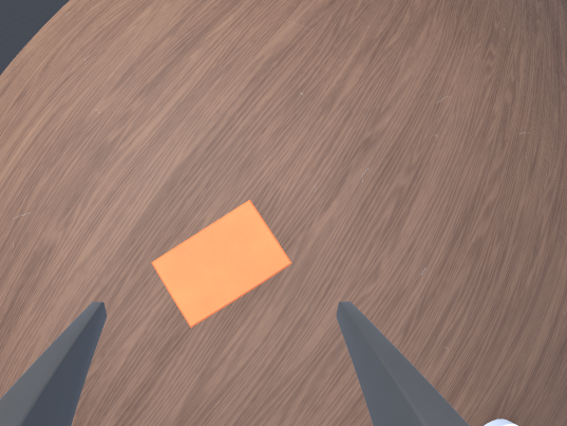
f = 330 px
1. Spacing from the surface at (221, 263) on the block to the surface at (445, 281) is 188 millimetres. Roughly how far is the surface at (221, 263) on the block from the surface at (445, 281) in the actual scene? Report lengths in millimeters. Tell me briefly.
I'll go with the given 188 millimetres.
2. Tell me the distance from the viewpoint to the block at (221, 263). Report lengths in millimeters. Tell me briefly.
That's 199 millimetres.
